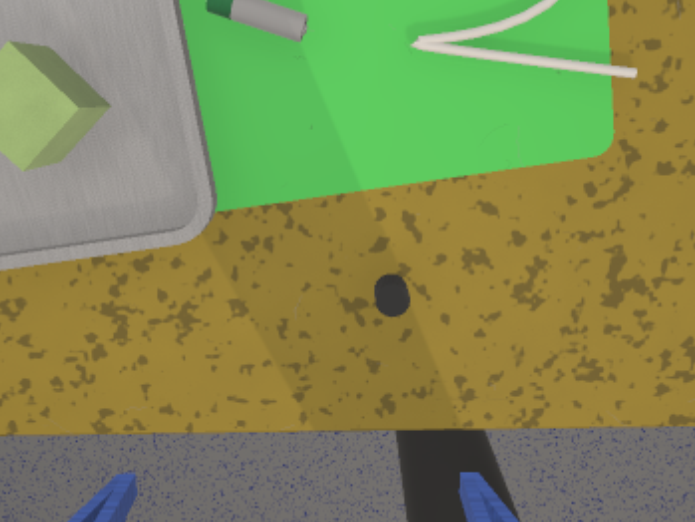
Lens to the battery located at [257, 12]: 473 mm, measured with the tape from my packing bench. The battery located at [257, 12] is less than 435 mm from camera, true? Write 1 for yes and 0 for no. 0
